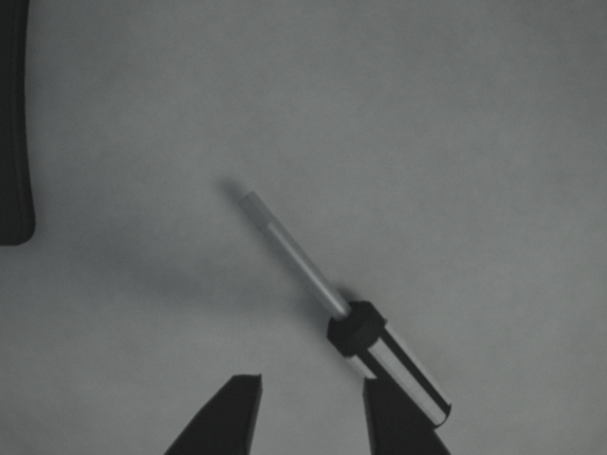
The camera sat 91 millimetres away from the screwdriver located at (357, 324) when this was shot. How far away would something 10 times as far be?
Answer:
Going by the figure you gave, it's 910 millimetres.
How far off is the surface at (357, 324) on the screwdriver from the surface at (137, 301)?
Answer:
Going straight from the surface at (357, 324) on the screwdriver to the surface at (137, 301) covers 70 millimetres.
